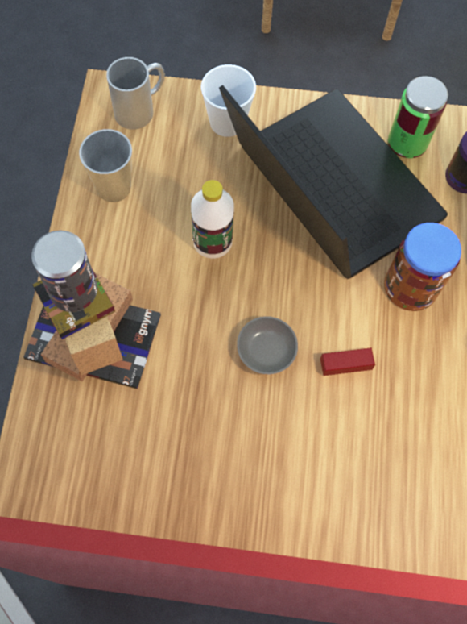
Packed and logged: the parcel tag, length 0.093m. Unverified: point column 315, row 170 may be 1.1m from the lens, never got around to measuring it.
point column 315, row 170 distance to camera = 1.337m
